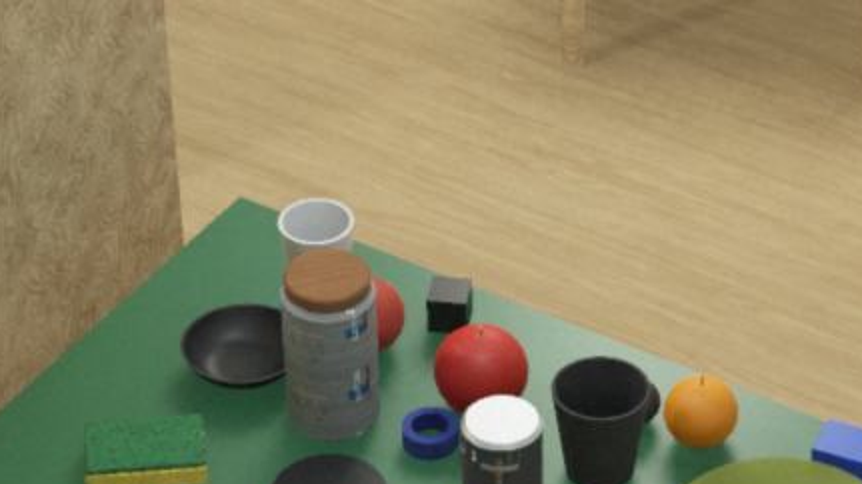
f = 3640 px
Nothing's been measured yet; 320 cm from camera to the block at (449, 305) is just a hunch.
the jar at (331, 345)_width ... 8 cm
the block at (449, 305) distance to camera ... 316 cm
